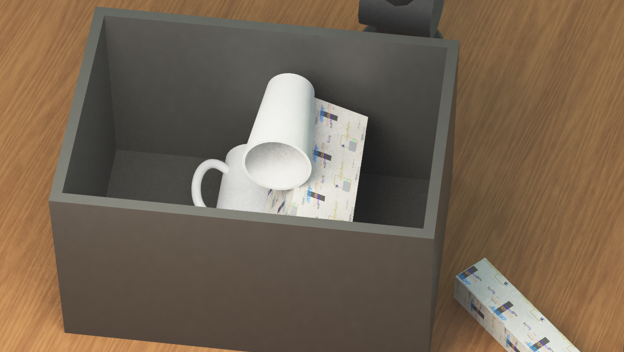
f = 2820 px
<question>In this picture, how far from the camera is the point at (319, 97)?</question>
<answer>Around 298 cm.</answer>
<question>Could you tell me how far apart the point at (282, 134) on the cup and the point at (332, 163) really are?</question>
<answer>Around 9 cm.</answer>
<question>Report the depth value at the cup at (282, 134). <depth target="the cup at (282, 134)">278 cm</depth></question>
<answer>278 cm.</answer>
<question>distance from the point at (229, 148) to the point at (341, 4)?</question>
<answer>Around 26 cm.</answer>
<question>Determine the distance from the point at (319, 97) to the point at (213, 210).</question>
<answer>Around 26 cm.</answer>
